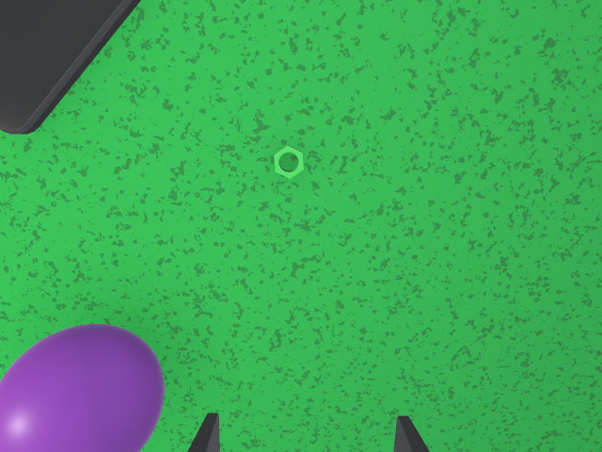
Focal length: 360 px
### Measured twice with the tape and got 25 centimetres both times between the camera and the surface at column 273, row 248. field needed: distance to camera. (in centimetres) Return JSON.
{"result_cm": 25}

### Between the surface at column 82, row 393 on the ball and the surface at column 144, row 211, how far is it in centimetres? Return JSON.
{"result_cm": 11}

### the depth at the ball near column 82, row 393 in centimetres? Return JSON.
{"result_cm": 19}

